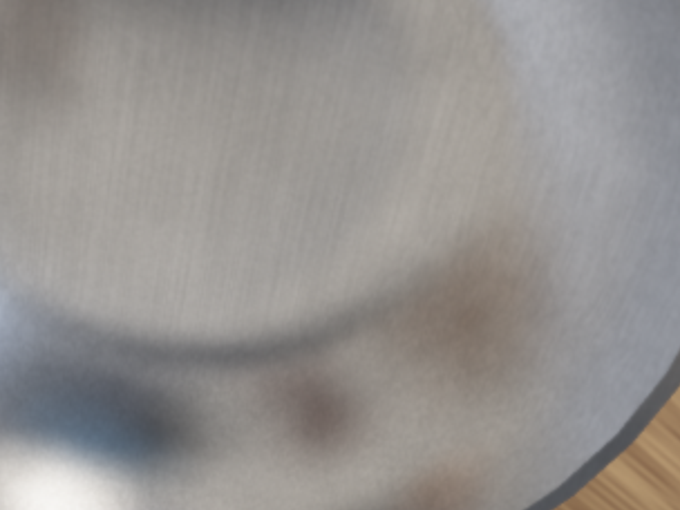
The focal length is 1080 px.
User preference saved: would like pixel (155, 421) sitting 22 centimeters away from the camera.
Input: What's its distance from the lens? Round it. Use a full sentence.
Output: The distance between the lens and pixel (155, 421) is 17 centimeters.
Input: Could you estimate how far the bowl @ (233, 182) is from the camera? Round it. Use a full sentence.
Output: Relative to the camera, the bowl @ (233, 182) sits at a depth of 16 centimeters.
